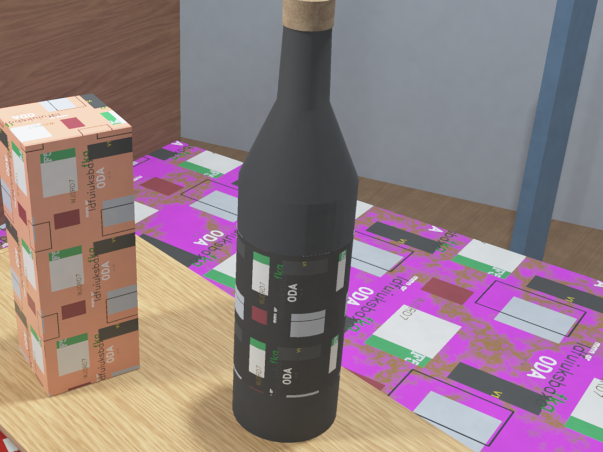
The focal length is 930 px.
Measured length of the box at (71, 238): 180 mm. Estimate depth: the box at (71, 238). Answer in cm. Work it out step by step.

Physical span: about 18.0 cm (from the question)
Opposite edges: (60, 99), (91, 383)
Apparent span = sqrt((91 - 60)^2 + (383 - 99)^2) = 286 px
Depth = focal length * physical span / apparent span = 930 * 18.0 / 286 = 58.5 cm
